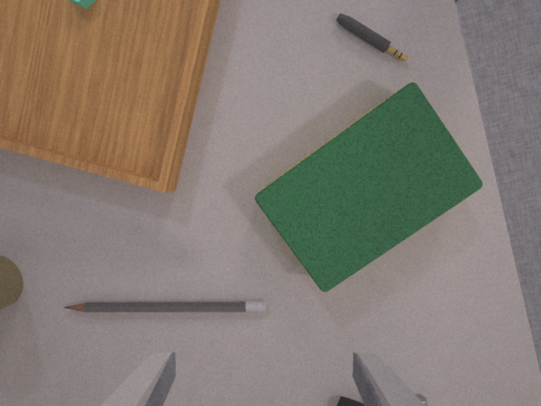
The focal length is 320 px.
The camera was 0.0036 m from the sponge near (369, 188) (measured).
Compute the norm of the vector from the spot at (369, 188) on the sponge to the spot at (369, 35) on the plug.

0.095 m.

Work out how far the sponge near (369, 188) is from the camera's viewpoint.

I think there's been a mix-up: it looks like 0.184 m, not 0.0036 m.

